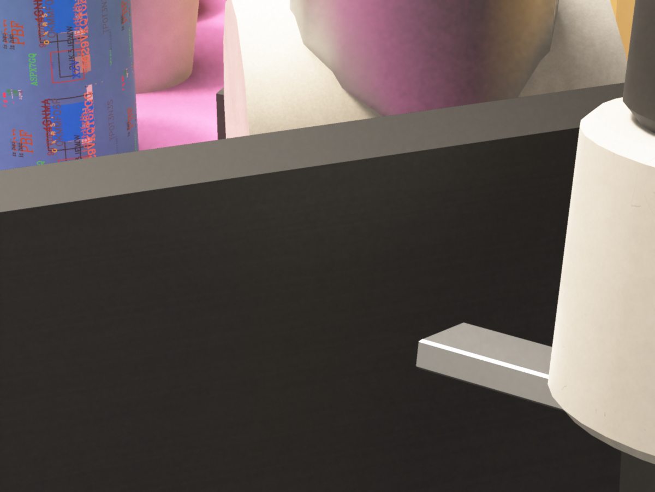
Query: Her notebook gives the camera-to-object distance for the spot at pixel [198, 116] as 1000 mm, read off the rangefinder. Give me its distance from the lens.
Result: 1000 mm
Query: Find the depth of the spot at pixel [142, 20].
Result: 1005 mm
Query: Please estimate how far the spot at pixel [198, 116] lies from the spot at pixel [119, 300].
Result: 584 mm
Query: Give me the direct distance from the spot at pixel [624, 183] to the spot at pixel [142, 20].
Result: 694 mm
